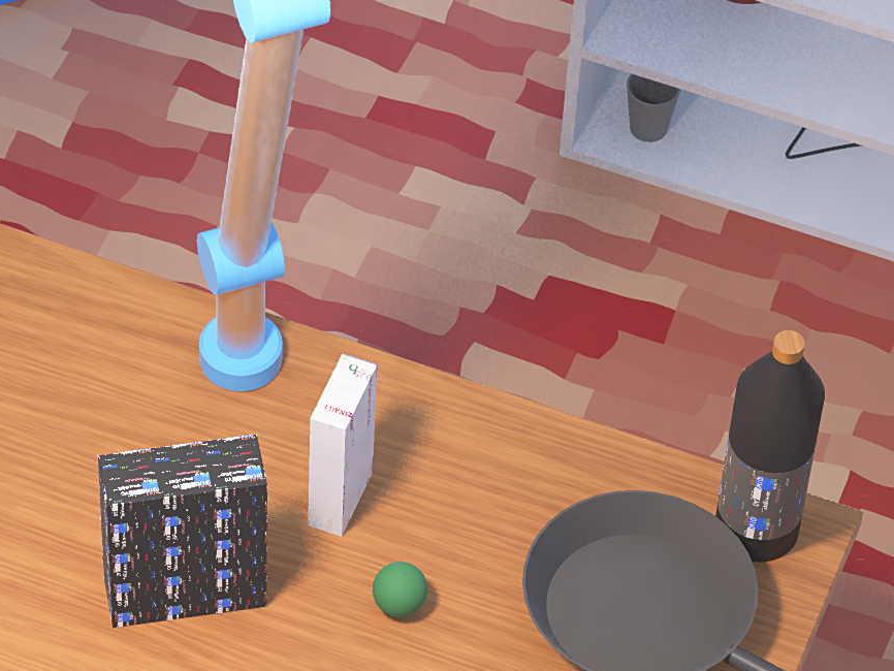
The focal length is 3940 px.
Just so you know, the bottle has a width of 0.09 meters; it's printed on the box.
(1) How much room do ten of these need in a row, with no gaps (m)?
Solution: 0.9
